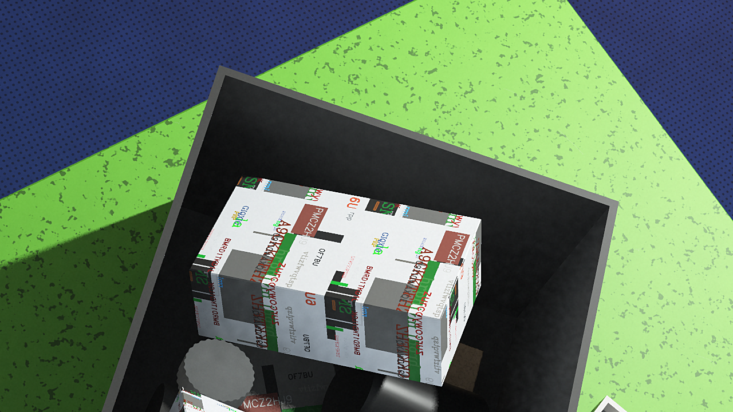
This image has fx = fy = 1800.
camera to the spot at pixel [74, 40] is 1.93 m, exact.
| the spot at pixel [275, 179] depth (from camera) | 1.09 m |
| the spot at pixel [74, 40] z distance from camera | 1.93 m |
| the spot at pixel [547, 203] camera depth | 1.03 m |
